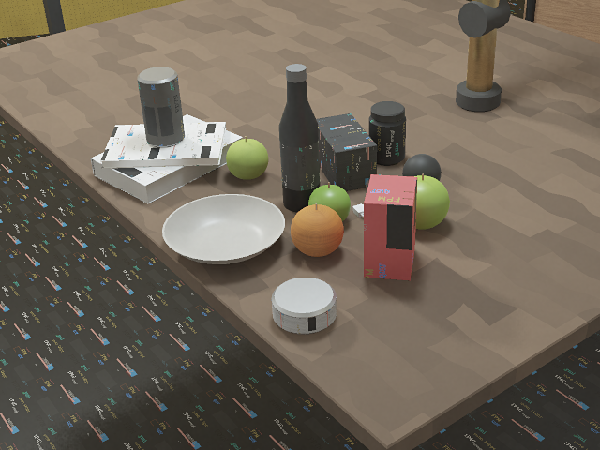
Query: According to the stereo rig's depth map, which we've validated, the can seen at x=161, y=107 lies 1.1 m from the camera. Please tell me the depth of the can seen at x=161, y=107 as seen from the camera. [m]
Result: 1.1 m
